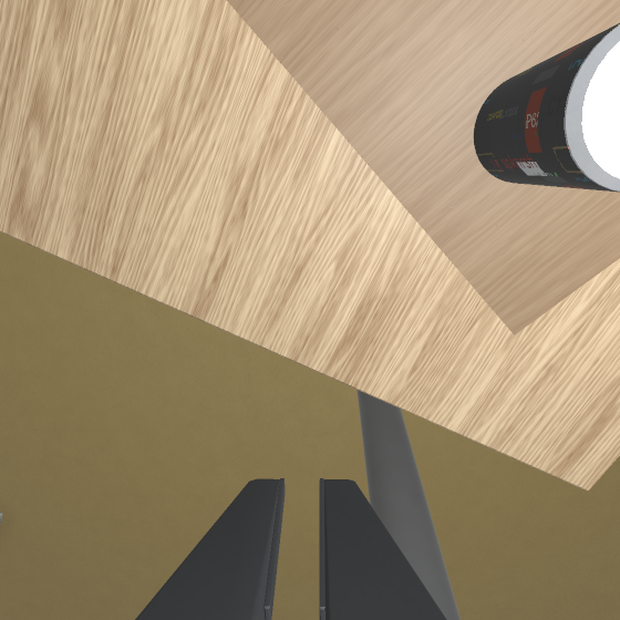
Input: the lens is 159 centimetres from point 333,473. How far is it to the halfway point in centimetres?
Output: 79.5 centimetres
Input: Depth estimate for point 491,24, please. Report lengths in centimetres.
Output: approx. 33.1 centimetres
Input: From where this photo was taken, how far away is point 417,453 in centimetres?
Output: approx. 154.2 centimetres
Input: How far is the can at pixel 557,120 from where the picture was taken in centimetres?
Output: approx. 22.1 centimetres
